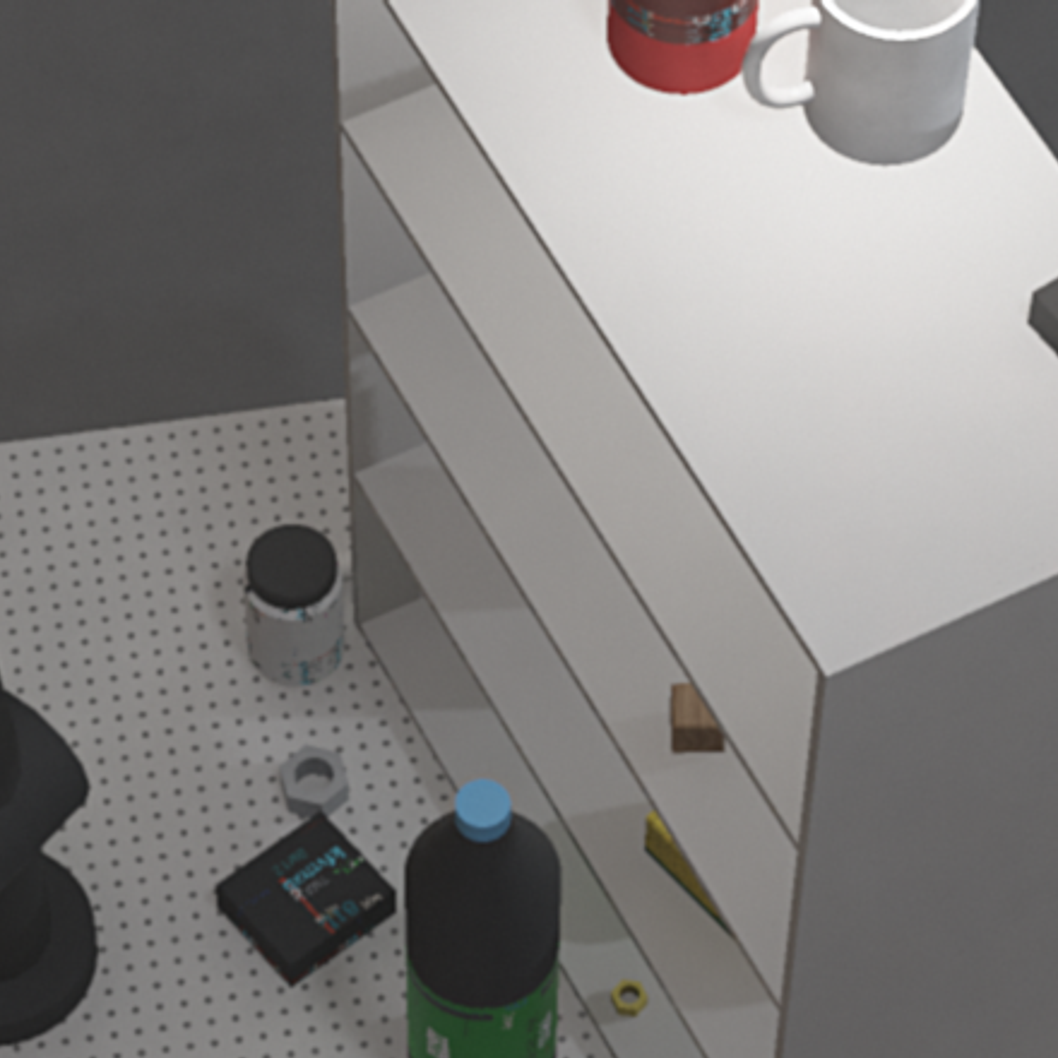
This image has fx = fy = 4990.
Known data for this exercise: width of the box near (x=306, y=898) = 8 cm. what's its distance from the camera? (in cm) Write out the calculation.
Real size = 8.0 cm (given)
Edges: (249, 939), (364, 857)
Apparent size = √((364 - 249)² + (939 - 857)²) = 141 px
Distance from the camera = focal length × real size / apparent size = 4990 × 8.0 / 141 = 283.1 cm
